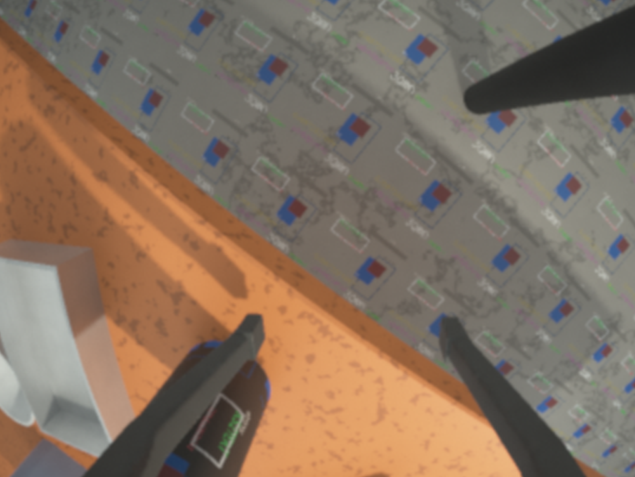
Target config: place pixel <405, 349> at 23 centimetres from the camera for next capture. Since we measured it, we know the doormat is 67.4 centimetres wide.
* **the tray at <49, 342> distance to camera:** 22.4 centimetres
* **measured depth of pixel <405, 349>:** 19.9 centimetres
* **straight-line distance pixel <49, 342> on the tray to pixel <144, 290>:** 11.8 centimetres
